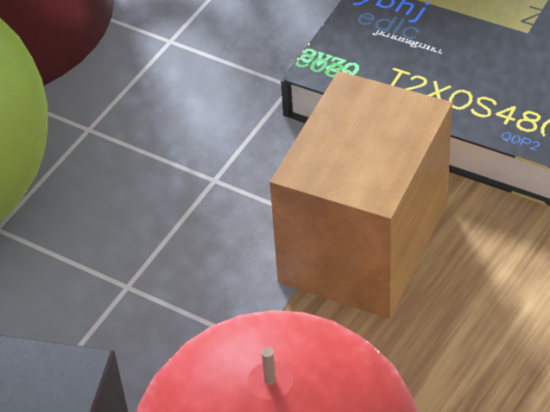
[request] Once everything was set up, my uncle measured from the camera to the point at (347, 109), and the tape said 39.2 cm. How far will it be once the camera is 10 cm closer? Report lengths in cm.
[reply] 29.2 cm.
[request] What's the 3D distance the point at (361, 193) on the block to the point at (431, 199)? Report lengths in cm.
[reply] 3.7 cm.
